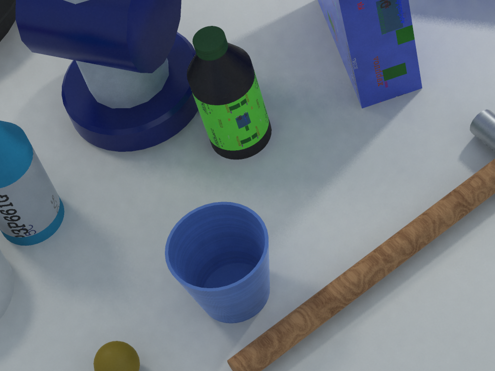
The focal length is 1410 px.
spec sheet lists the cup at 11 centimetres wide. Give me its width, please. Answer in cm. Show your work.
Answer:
Real size = 11.0 cm (given)
Answer: 11.0 cm
